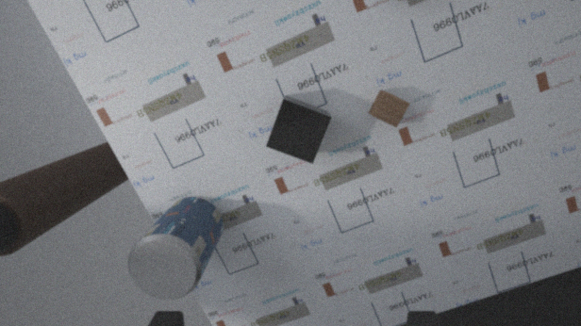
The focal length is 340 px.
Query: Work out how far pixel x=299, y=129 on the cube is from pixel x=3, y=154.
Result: Somewhere around 1591 mm.
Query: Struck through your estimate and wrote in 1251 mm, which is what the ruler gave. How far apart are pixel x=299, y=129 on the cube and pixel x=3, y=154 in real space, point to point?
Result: 1251 mm, as you mentioned.
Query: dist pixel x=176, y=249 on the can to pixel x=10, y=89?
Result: Straight line: 1145 mm.
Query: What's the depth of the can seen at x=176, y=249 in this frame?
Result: It's 263 mm away.
